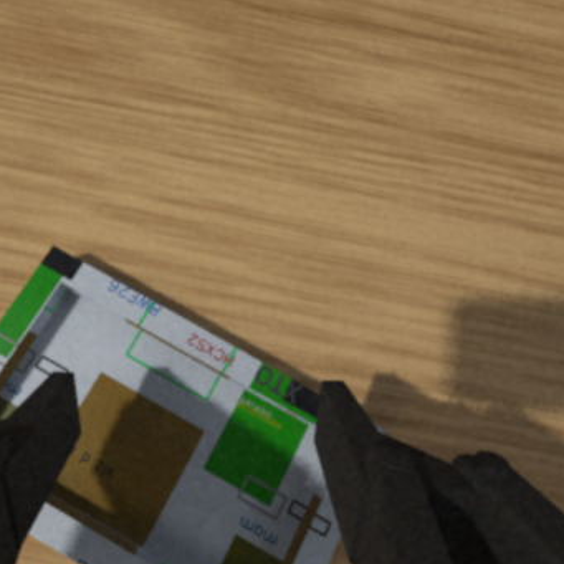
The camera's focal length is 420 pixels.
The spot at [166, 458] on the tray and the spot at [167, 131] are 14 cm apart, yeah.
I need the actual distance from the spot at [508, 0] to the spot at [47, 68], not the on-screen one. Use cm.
Roughly 23.7 centimeters

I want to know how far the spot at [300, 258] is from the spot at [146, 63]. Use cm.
Roughly 11.7 centimeters

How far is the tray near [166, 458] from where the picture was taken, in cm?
Roughly 14.6 centimeters

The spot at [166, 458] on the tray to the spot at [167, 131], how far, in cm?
14 centimeters

